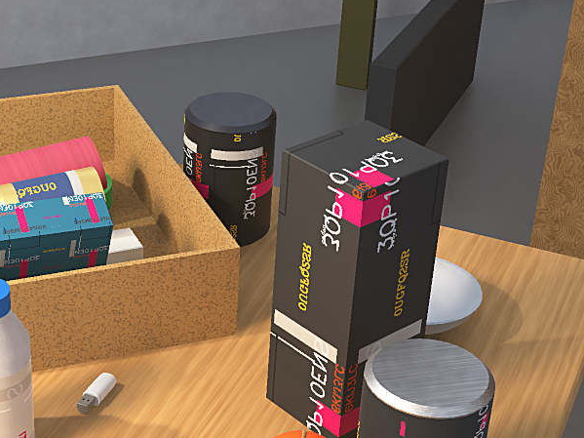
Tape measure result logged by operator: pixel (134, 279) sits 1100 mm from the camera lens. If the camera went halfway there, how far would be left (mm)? 550 mm
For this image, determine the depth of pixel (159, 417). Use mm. roughly 1061 mm
